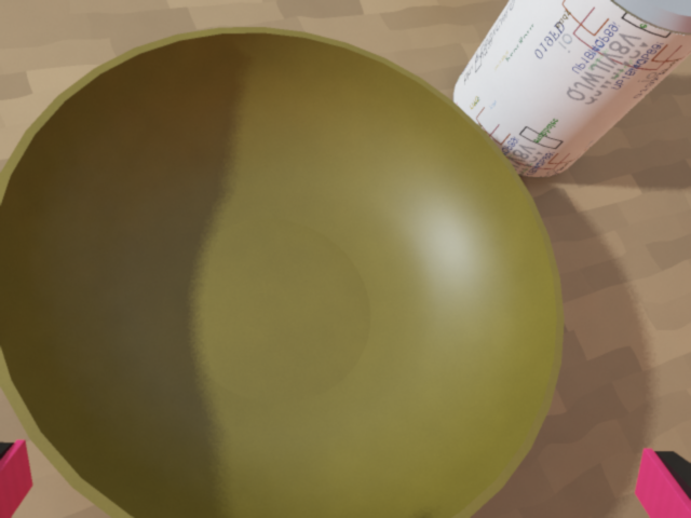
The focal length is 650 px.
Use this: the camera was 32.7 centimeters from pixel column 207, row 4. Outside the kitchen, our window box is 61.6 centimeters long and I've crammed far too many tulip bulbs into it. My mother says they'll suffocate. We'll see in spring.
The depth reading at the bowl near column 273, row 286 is 26.8 centimeters.
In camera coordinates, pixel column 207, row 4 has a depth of 32.7 centimeters.
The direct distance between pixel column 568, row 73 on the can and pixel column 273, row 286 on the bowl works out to 15.1 centimeters.
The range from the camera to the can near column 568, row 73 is 27.1 centimeters.
